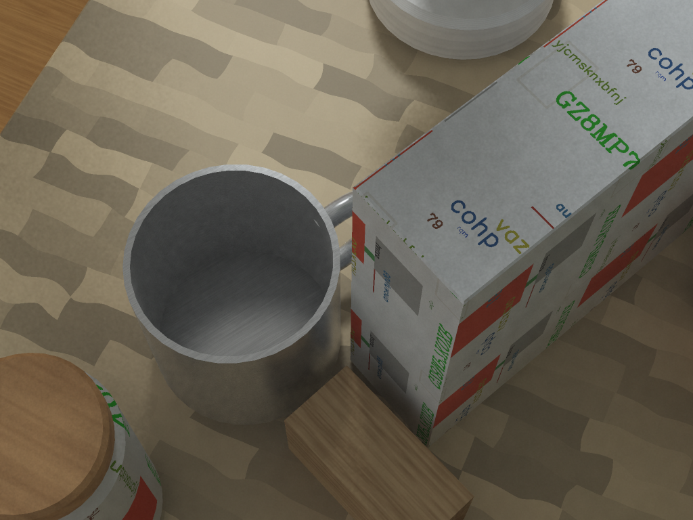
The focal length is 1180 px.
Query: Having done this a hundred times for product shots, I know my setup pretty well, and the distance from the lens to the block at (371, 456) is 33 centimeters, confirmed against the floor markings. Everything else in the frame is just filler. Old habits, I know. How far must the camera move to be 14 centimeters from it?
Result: 19 centimeters
